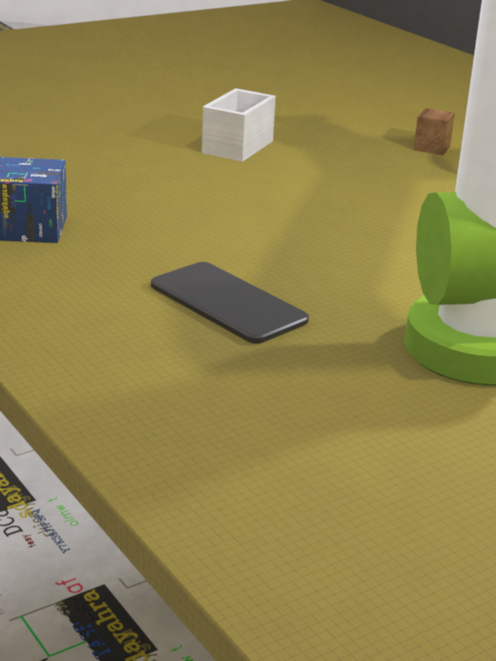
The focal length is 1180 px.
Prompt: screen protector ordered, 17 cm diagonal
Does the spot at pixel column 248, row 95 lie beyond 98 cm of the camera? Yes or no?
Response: yes

